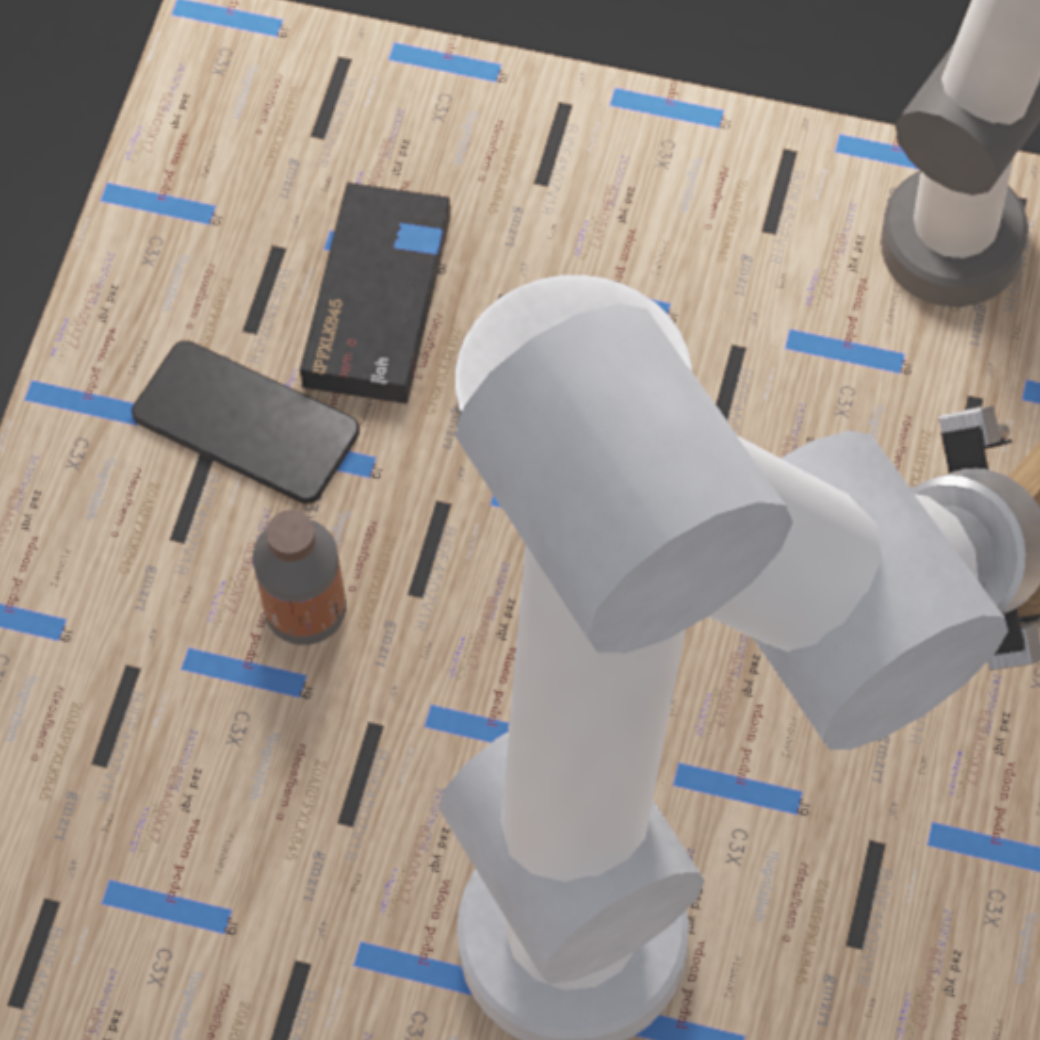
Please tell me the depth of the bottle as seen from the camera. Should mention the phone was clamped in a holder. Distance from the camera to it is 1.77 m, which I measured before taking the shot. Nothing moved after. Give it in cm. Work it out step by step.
Distance = 177.0 cm (given)
So the depth is 177.0 cm.
